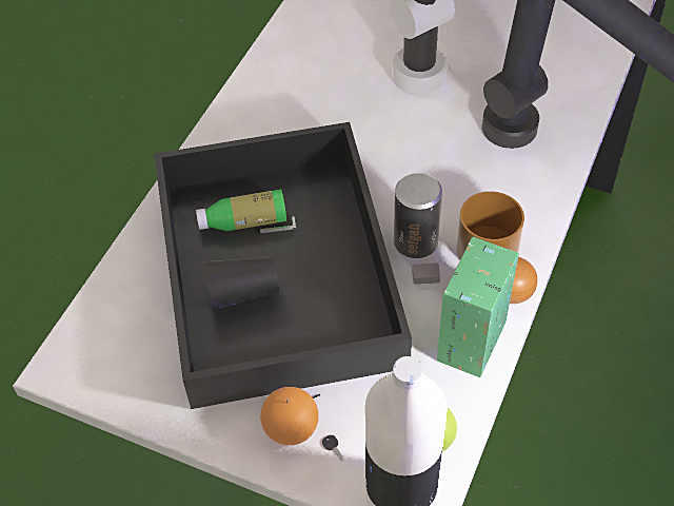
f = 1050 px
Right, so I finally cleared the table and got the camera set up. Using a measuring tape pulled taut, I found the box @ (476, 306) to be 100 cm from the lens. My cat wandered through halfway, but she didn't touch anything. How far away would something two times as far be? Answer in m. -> 2 m
